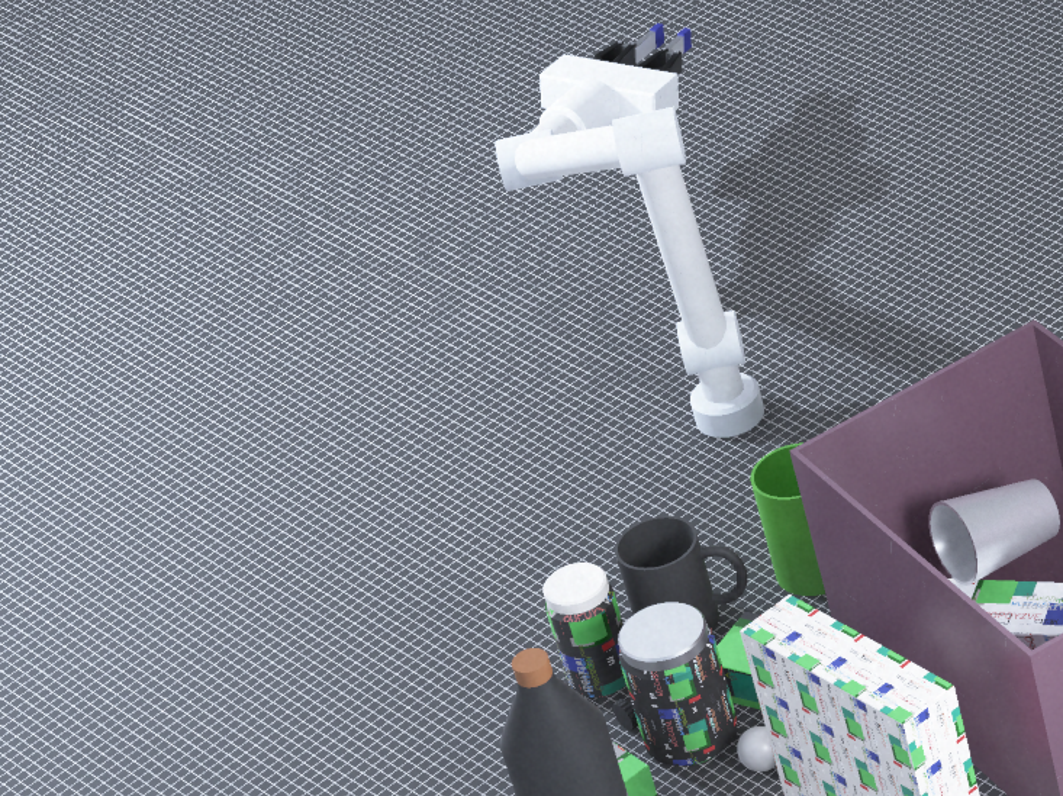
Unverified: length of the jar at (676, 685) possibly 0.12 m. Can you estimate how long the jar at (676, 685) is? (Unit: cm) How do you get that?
Distance from the camera ≈ 365.3 cm
Opposite edges: (653, 605), (700, 762)
Size in the image = sqrt((700 - 653)^2 + (762 - 605)^2) = 164 px
Focal length ≈ 4170 px
Real size = distance from the camera * size in the image / focal length = 365.3 * 164 / 4170 = 14.4 cm
